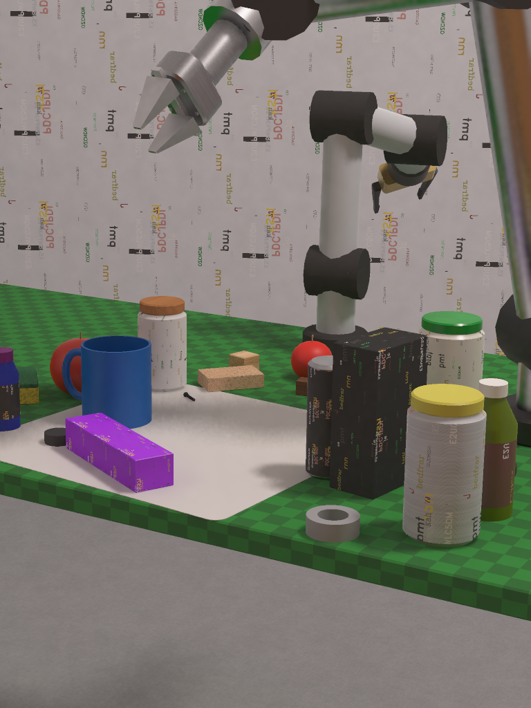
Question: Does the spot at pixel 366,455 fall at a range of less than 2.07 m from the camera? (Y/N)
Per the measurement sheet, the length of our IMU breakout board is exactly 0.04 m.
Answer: Y

